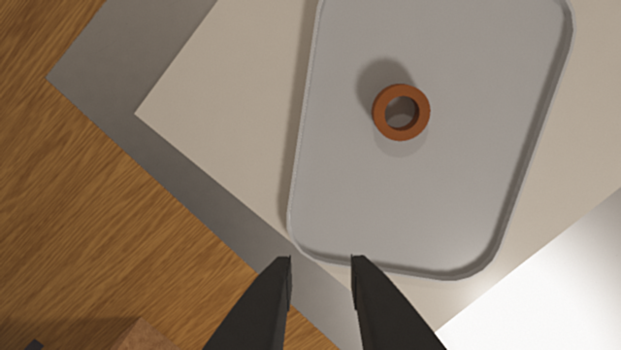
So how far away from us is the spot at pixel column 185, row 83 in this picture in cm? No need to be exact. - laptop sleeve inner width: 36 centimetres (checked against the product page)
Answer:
Approximately 35 centimetres
